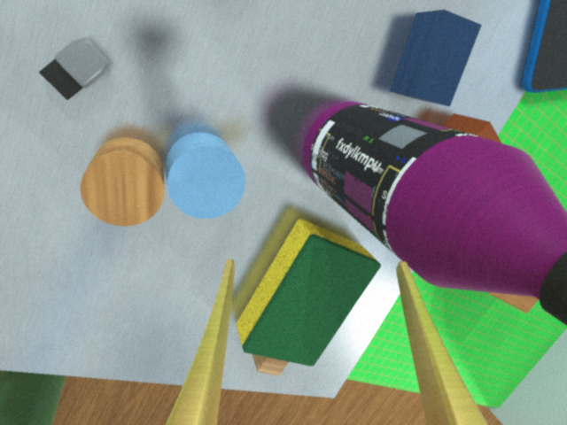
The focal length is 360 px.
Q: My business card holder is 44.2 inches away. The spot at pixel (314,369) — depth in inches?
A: 14.3
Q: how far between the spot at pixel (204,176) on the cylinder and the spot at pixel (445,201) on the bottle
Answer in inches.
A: 5.1
